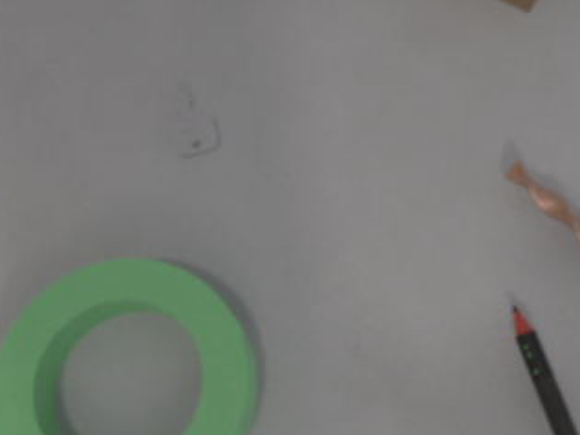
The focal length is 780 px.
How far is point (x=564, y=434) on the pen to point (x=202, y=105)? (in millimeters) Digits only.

245

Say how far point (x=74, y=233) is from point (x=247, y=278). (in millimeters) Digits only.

93

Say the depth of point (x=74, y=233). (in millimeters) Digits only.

406

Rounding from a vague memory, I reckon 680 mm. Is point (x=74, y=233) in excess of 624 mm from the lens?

No.

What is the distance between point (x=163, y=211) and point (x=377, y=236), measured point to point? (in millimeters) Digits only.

110

